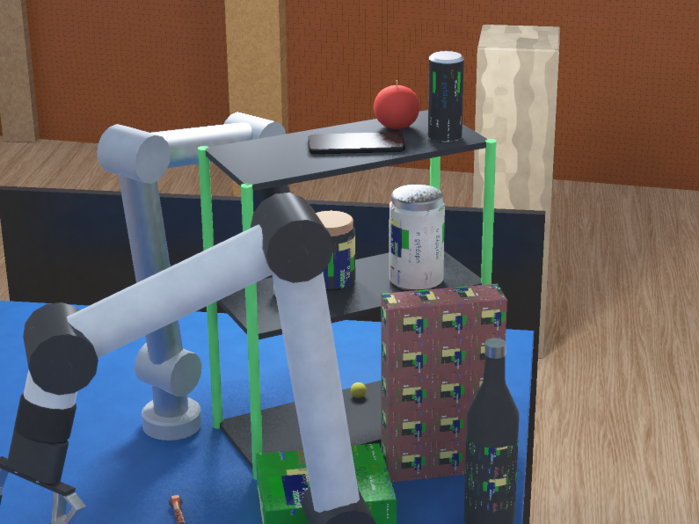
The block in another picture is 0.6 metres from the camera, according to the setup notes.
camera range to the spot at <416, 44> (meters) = 5.12
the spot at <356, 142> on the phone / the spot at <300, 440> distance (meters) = 0.51
